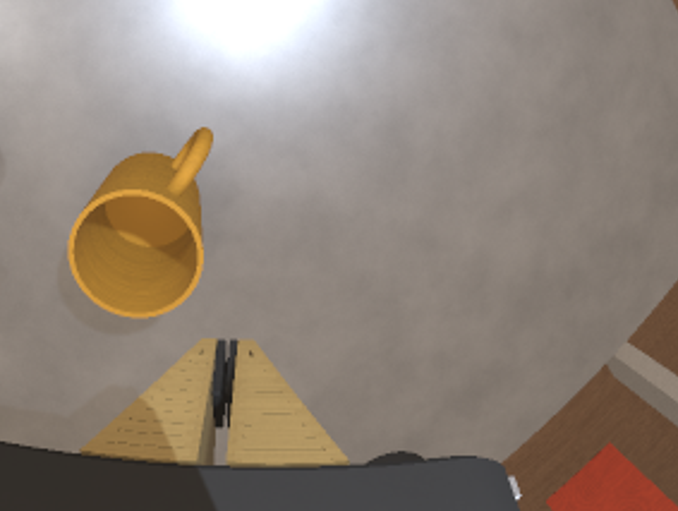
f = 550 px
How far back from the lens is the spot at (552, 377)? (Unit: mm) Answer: 539 millimeters
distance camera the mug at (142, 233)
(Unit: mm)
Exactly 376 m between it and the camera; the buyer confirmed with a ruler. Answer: Roughly 376 millimeters. The 376 m figure must have the wrong number or unit.
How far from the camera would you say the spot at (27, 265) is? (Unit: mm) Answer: 365 millimeters
